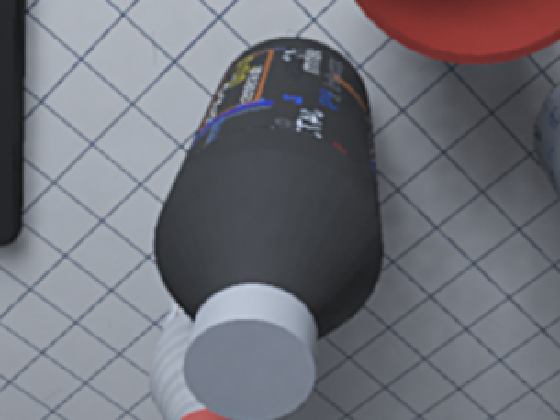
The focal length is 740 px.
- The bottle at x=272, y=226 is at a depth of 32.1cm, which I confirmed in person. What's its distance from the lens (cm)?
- 32.1 cm
